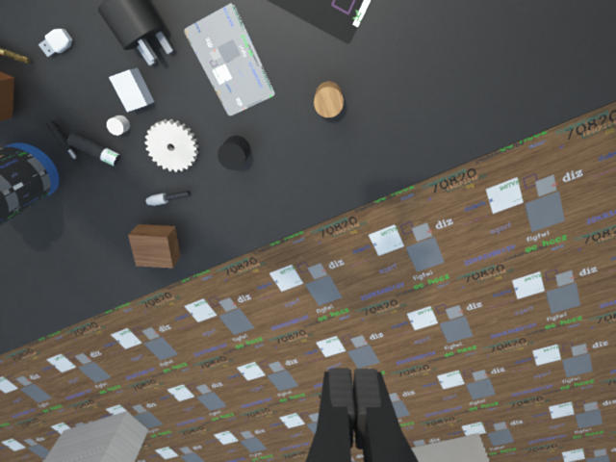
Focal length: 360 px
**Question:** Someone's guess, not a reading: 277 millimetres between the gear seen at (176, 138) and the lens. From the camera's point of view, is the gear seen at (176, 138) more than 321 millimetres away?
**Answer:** yes

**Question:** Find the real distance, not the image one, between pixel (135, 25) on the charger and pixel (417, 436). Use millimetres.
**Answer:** Somewhere around 1942 millimetres.

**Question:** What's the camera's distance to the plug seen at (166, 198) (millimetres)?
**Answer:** Somewhere near 419 millimetres.

